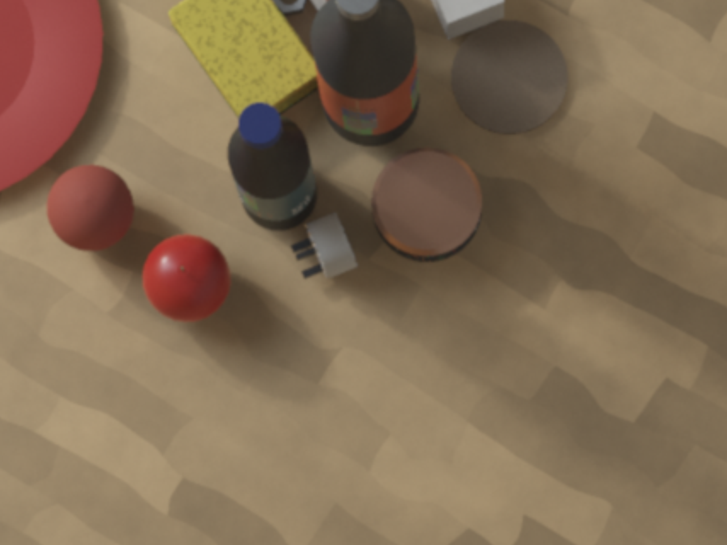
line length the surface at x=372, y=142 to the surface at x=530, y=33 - 0.5 feet
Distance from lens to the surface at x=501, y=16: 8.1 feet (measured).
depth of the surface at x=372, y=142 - 8 feet
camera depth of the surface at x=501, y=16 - 8.1 feet
